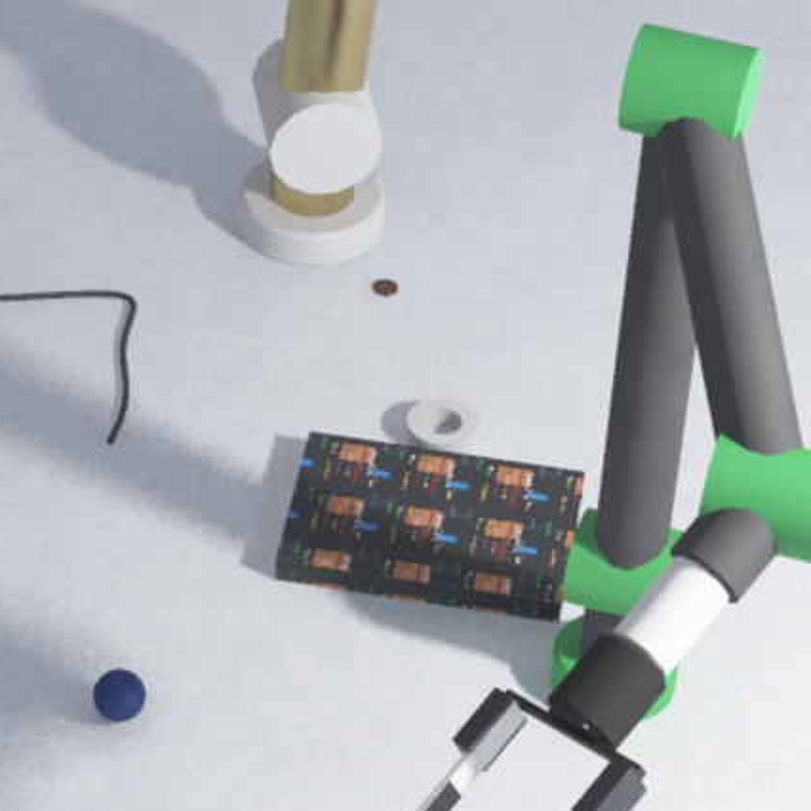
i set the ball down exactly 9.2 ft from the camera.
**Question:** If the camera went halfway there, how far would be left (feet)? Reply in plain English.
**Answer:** That would be 4.6 ft.

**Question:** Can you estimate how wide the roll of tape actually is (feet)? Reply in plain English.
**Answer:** The span of the roll of tape from edge to edge is 0.2 ft.

